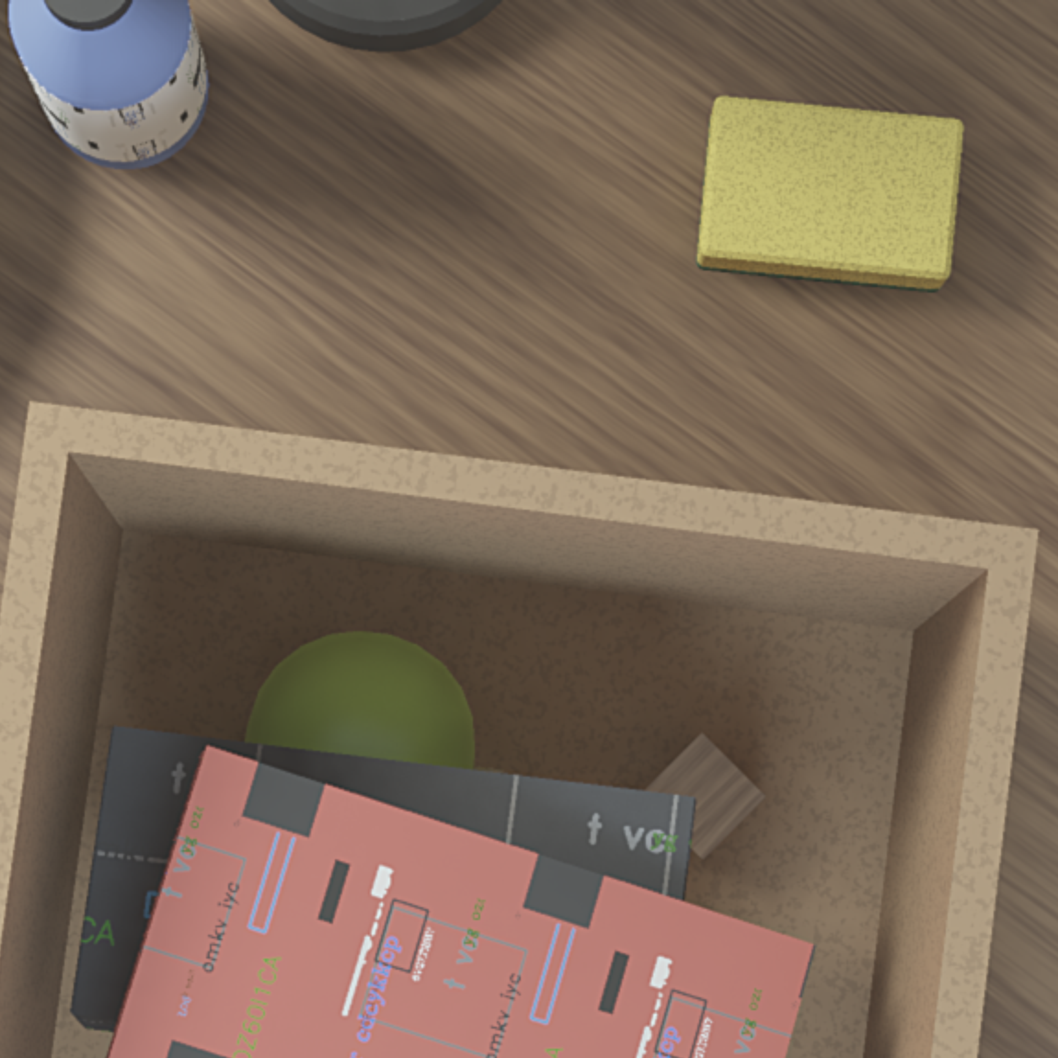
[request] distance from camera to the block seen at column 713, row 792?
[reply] Maybe 1.49 m.
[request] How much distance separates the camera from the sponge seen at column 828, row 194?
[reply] That's 1.51 m.
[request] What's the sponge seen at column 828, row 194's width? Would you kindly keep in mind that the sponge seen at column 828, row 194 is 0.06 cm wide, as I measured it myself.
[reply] It looks closer to 0.06 m, so I'd double-check that 0.06 cm.
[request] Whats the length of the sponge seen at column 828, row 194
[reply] close to 0.09 m
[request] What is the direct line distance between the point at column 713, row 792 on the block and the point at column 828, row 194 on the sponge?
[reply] I get 0.21 m.
